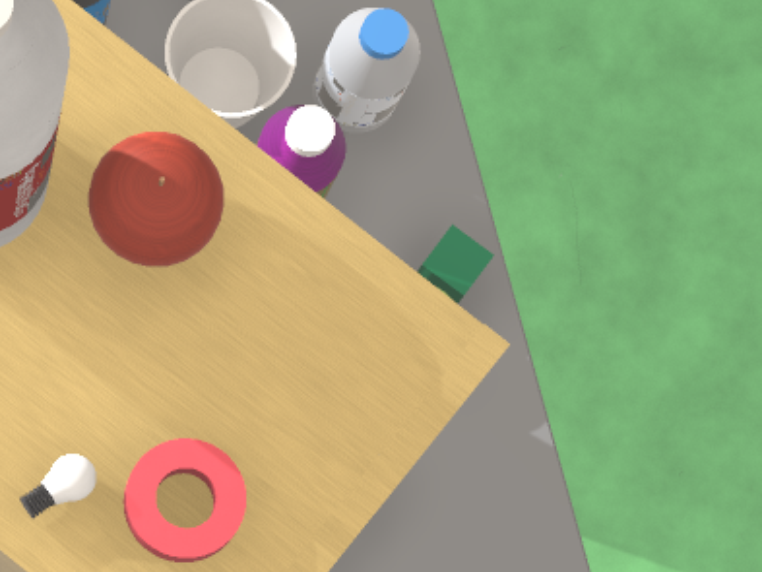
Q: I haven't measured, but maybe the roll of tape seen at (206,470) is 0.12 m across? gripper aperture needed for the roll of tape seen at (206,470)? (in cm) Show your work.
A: Distance: about 176.1 cm
Opposite edges: (125, 500), (245, 500)
Size in the image = 245 - 125 = 120 px
Focal length: about 3370 px
Real size = distance * size in the image / focal length = 176.1 * 120 / 3370 = 6.3 cm
